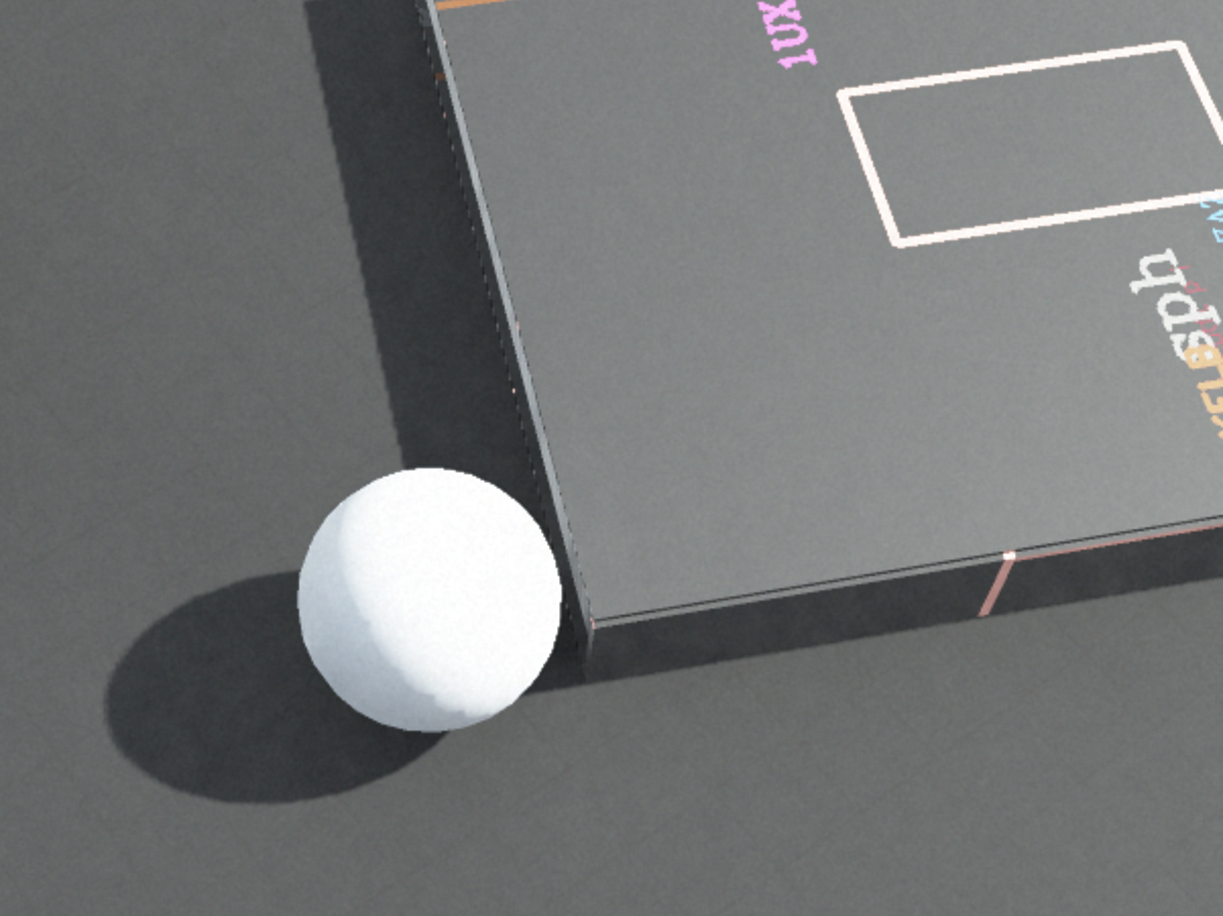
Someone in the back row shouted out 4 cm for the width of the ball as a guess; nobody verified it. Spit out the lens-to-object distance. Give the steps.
Real size: about 3.9 cm
Edges: (298, 600), (558, 600)
Size in the image = 558 - 298 = 260 px
Focal length: about 2210 px
Depth = focal length * real size / size in the image = 2210 * 3.9 / 260 = 33.1 cm
